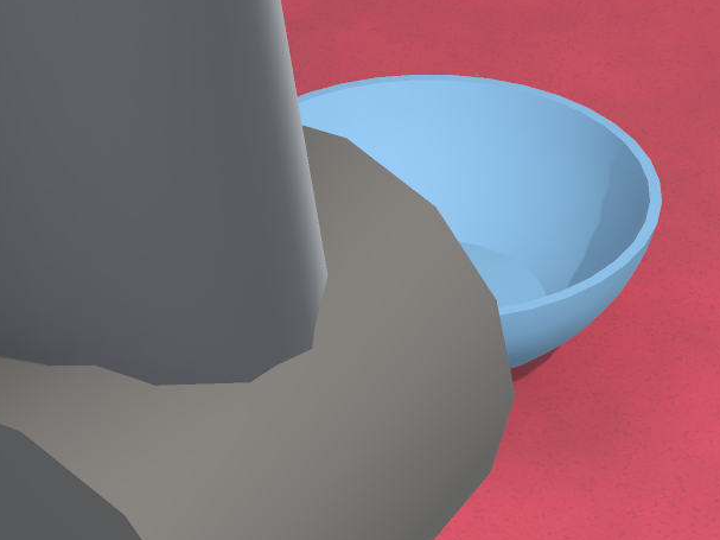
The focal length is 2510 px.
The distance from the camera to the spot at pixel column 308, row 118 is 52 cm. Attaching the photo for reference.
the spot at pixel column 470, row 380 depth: 32.3 cm
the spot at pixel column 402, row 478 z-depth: 31.1 cm
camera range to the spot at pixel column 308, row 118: 52 cm
